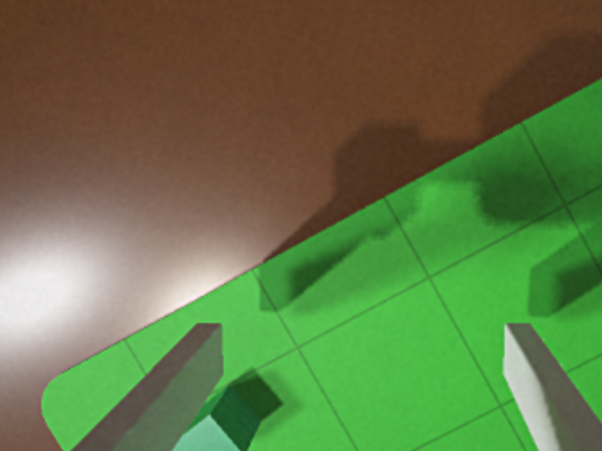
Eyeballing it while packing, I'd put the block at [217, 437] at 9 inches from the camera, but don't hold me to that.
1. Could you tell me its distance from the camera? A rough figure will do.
Somewhere near 7 inches.
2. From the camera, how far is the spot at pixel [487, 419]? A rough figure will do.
Estimated at 7 inches.
